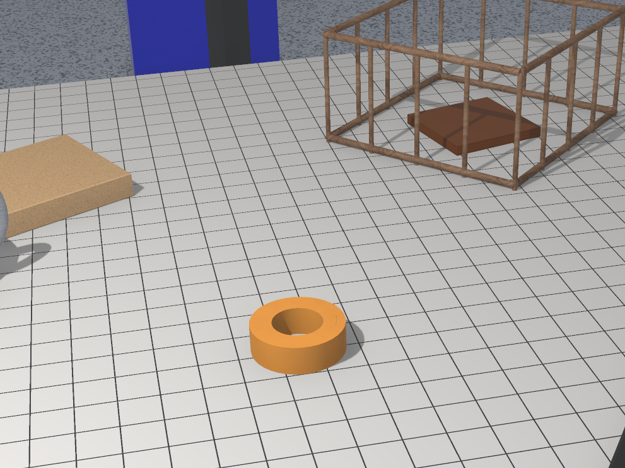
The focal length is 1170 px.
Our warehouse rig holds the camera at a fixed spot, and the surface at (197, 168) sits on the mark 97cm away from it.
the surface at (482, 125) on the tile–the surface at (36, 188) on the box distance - 38.1cm
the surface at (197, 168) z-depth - 97cm
